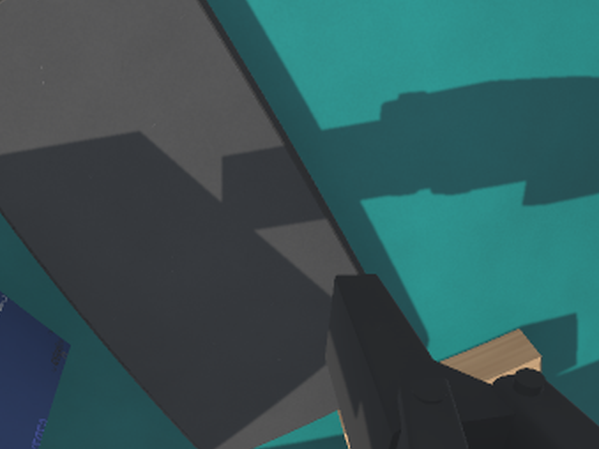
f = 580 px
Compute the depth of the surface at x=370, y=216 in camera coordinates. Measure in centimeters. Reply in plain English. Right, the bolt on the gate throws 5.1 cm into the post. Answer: The distance between the lens and the surface at x=370, y=216 is 16.2 cm.
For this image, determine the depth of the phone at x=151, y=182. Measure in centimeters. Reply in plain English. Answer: The camera sees the phone at x=151, y=182 at a depth of 13.9 cm.
